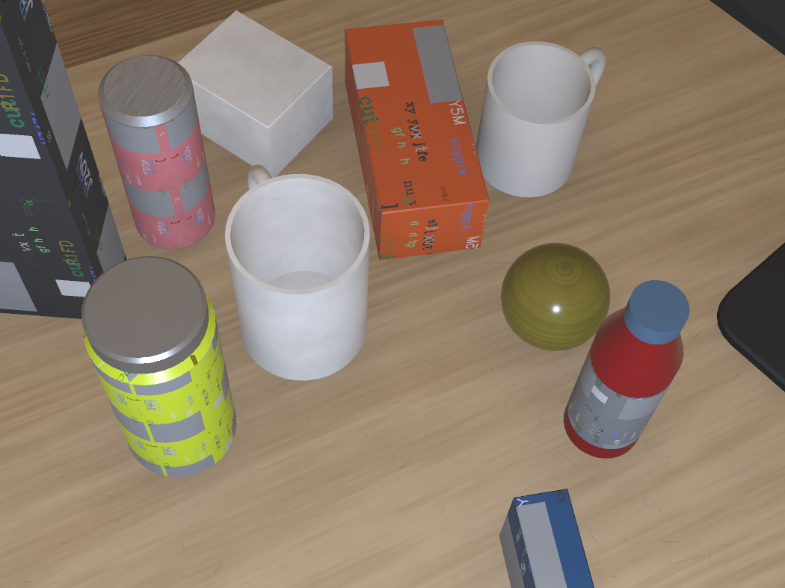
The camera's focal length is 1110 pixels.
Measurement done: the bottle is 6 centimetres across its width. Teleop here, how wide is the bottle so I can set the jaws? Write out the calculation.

True span: about 6.0 cm (as stated)
So the width is 6.0 cm.
